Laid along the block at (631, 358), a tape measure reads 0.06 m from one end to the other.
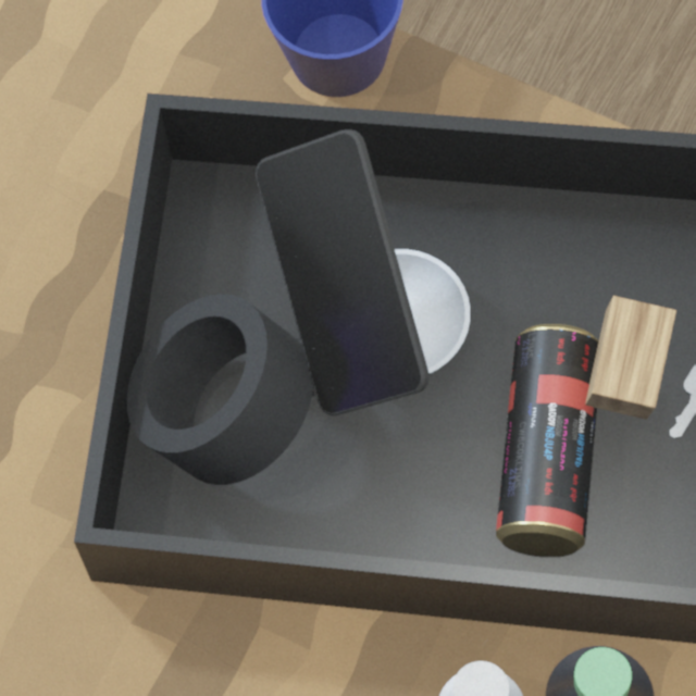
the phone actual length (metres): 0.15
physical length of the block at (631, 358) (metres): 0.06
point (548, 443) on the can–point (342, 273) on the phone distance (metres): 0.14
